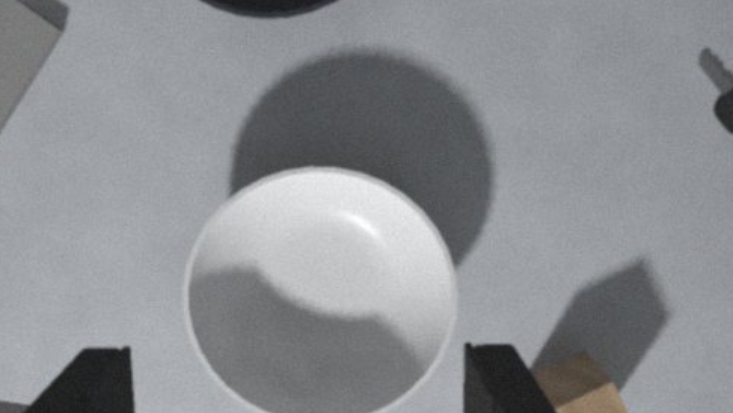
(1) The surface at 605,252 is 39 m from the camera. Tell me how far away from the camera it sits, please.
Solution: I think there's been a mix-up: it looks like 39 cm, not 39 m.
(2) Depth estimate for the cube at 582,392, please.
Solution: approximately 36.7 cm
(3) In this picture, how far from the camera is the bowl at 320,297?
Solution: approximately 38.3 cm
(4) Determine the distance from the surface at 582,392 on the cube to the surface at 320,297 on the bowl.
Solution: approximately 15.3 cm
